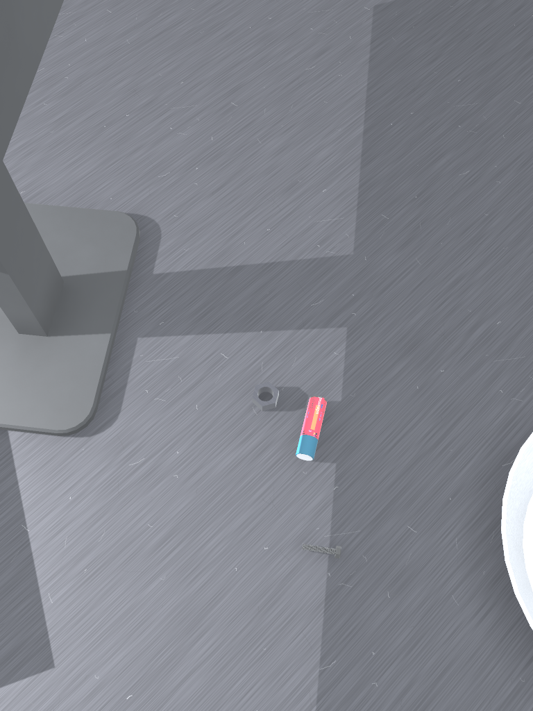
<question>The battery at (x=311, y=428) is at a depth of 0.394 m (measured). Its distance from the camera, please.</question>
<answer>0.394 m</answer>
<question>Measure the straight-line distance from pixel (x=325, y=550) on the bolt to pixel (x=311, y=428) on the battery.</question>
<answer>0.067 m</answer>
